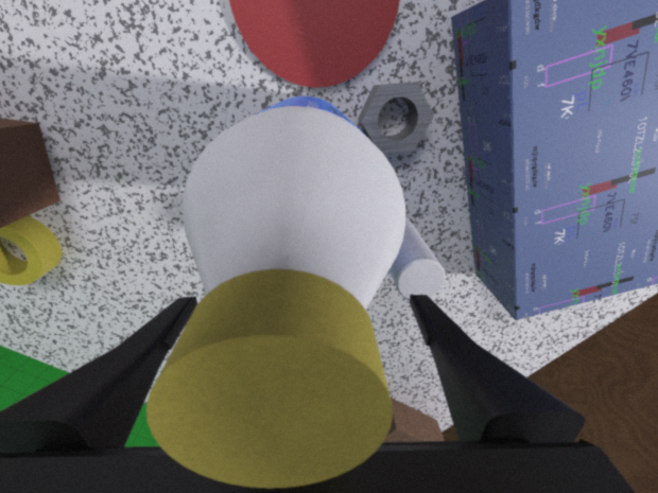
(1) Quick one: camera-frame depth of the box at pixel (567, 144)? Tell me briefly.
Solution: 0.156 m or so.
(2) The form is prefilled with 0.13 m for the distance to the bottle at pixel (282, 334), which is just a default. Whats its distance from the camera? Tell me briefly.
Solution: Somewhere near 0.032 m.
